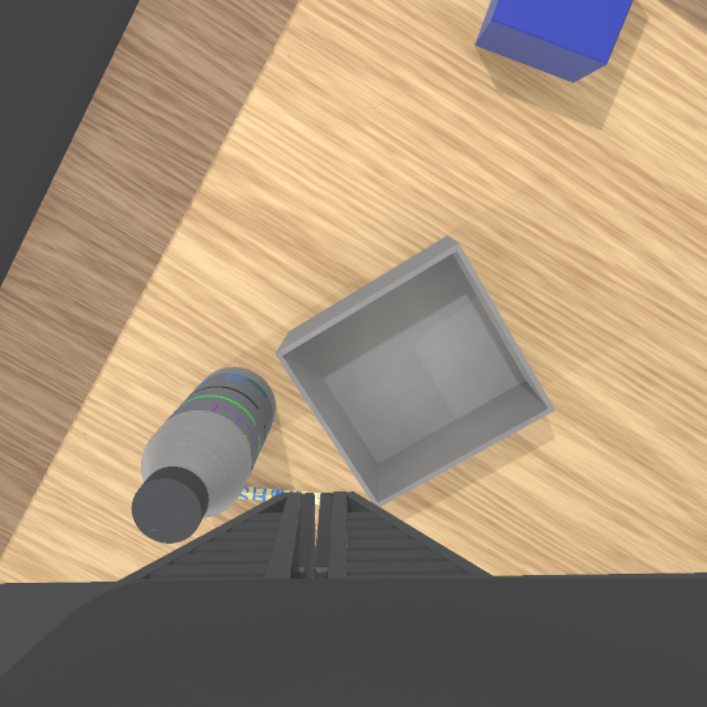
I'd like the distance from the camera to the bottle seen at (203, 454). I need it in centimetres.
31.7 cm
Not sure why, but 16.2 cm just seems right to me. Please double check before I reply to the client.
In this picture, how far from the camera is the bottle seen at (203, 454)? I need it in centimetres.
31.7 cm
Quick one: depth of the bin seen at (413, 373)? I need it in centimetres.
42.5 cm
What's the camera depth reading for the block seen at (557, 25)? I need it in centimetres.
32.5 cm
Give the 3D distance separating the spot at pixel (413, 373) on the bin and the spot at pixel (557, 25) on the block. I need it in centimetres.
20.3 cm
